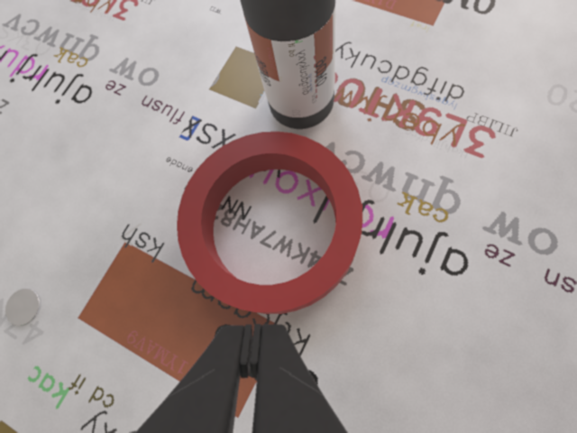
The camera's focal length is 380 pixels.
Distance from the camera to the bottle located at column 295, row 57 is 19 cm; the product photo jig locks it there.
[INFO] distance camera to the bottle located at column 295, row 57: 19 cm
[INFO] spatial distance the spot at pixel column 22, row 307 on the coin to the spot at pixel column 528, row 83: 36 cm
